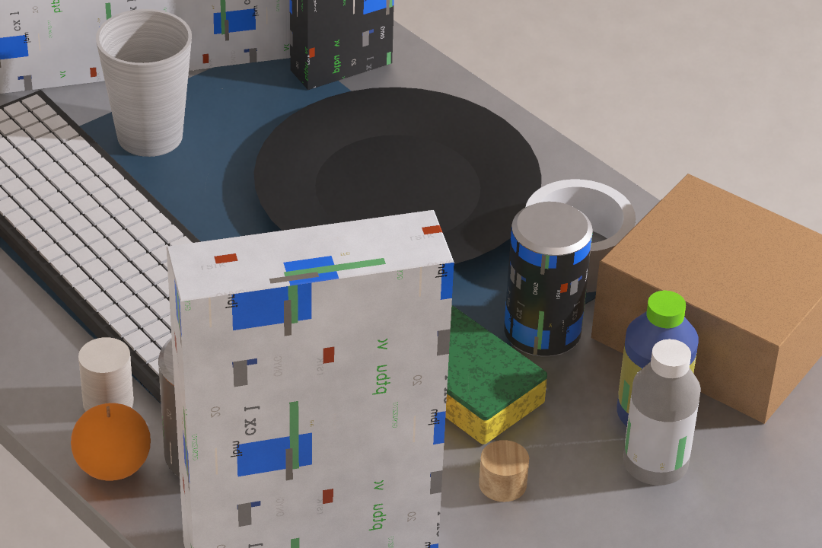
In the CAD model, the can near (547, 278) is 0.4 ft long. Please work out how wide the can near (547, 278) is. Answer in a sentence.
Width-wise, the can near (547, 278) comes in at 0.2 ft.
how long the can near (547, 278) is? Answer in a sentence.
Along its longest axis, the can near (547, 278) measures 0.4 ft.
